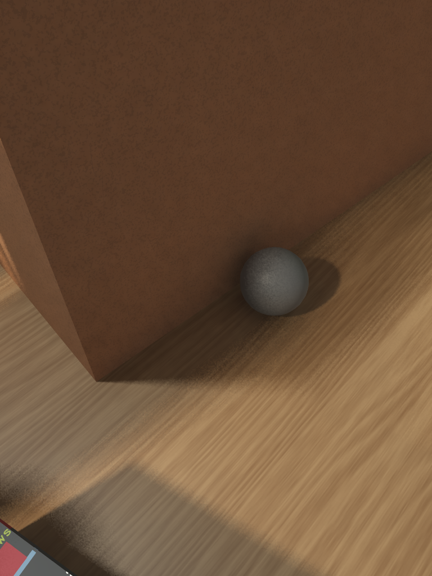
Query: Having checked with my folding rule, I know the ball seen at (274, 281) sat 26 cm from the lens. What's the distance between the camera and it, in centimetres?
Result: 26 cm
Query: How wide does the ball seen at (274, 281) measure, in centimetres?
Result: about 3.8 cm
